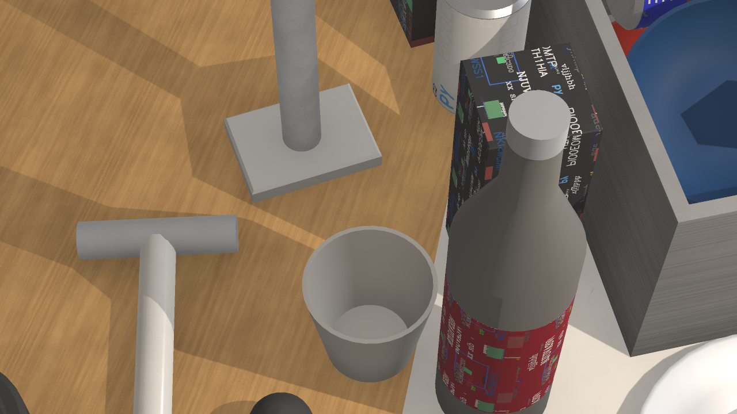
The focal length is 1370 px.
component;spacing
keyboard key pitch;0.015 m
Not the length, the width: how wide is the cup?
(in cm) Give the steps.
Depth ≈ 85.4 cm
Endpoints: (303, 274), (424, 326)
Span in the image = √((424 − 303)² + (326 − 274)²) = 132 px
Actual span = depth × span in the image ÷ focal length = 85.4 × 132 ÷ 1370 = 8.2 cm
